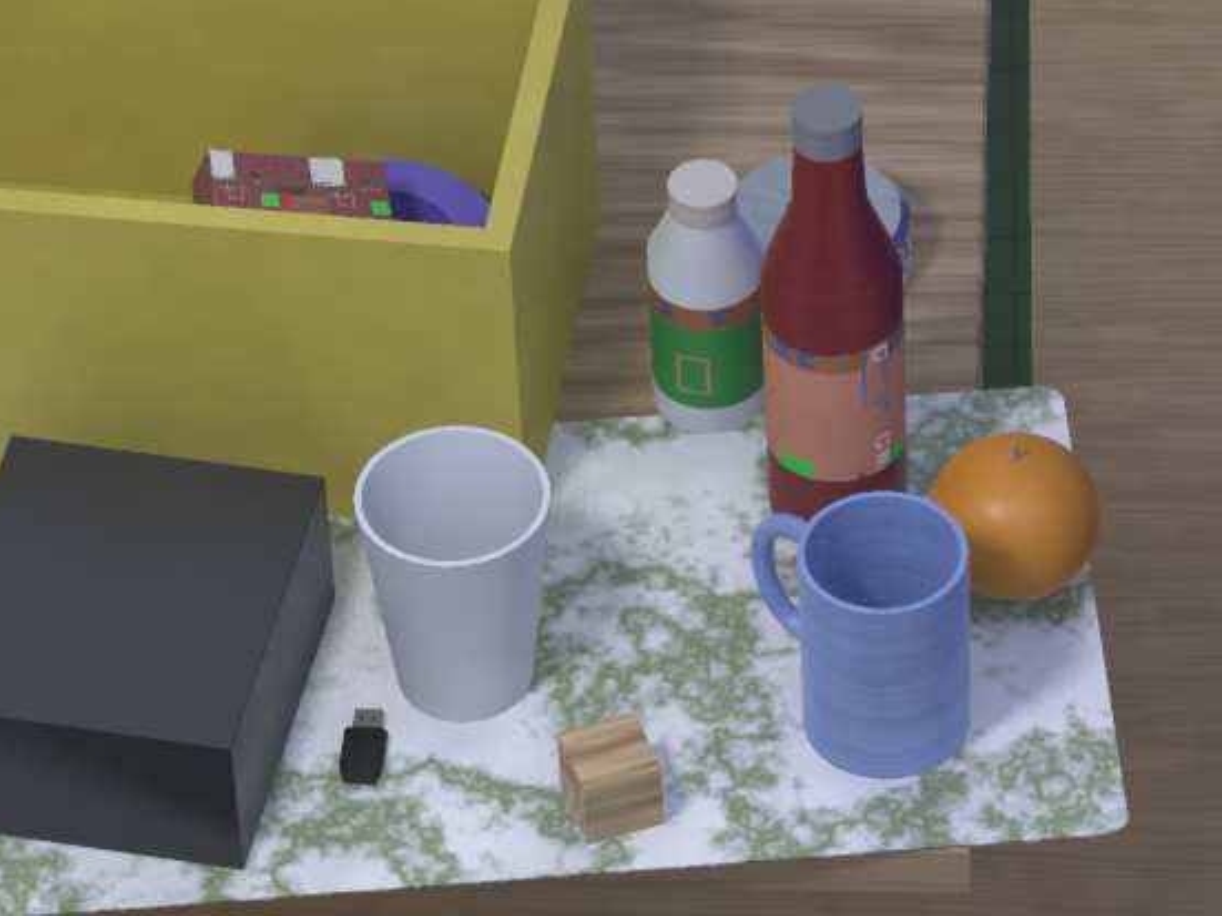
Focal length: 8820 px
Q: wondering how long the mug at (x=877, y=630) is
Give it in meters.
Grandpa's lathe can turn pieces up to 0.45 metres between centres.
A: Looks like 0.12 metres.
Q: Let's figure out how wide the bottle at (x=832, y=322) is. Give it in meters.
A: Maybe 0.06 metres.
